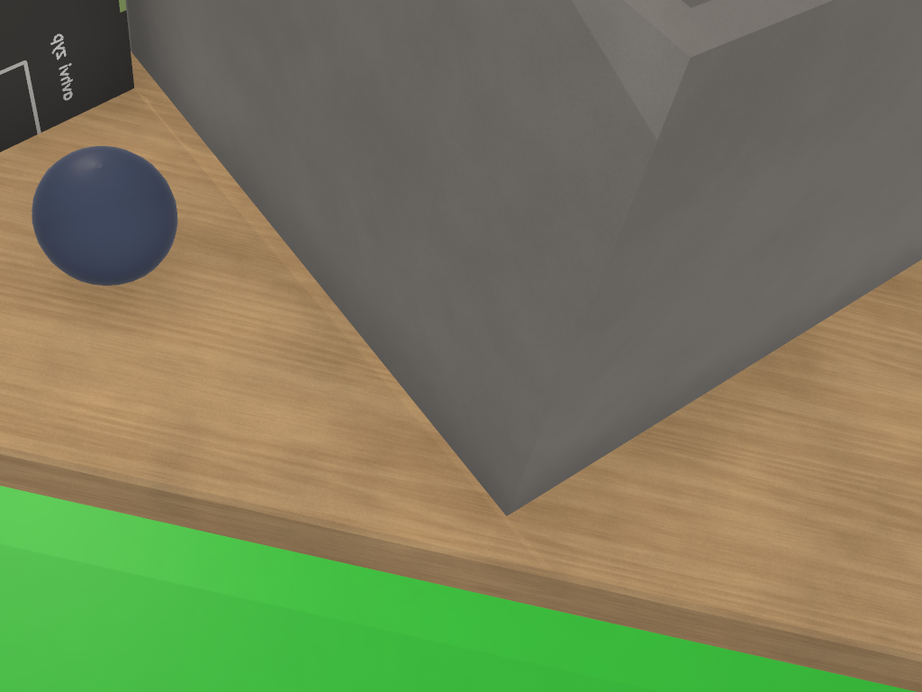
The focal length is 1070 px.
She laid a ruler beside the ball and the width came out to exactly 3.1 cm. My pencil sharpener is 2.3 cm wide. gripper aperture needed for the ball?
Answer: 3.1 cm
